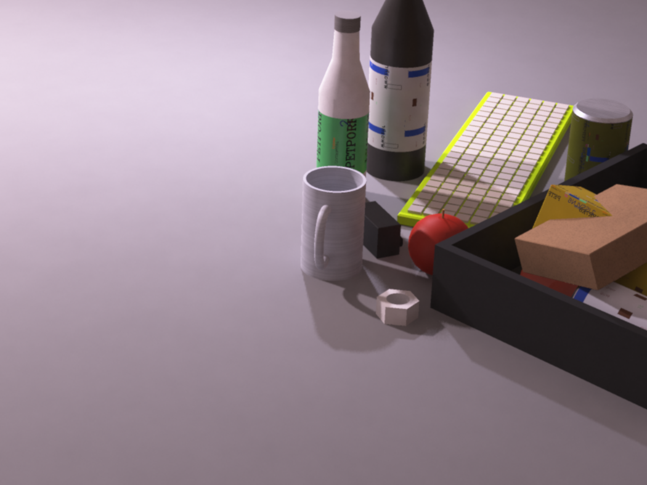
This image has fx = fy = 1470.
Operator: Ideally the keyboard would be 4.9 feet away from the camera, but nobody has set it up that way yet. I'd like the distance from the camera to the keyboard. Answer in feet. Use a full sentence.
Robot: The z-distance from the camera to the keyboard is 6.2 feet.
